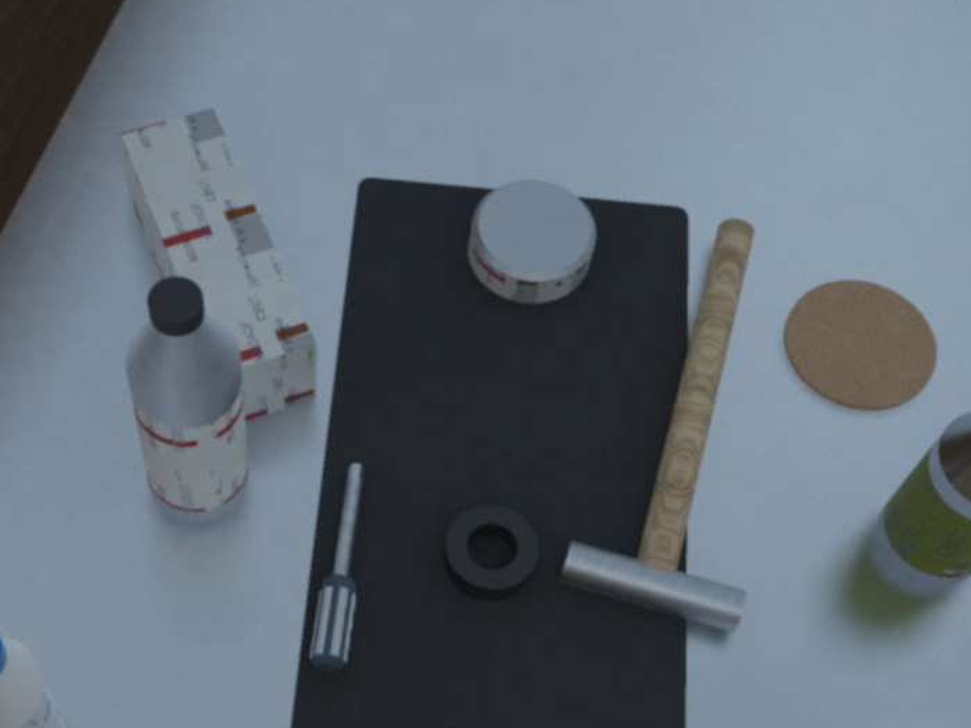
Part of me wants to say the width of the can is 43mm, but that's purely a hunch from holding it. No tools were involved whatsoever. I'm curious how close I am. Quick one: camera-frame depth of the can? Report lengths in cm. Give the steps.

Physical size ≈ 8.3 cm
Edges: (470, 231), (591, 251)
Size in pixels = sqrt((591 - 470)^2 + (251 - 231)^2) = 123 px
Focal length ≈ 1530 px
Depth = focal length * physical size / size in pixels = 1530 * 8.3 / 123 = 103.2 cm
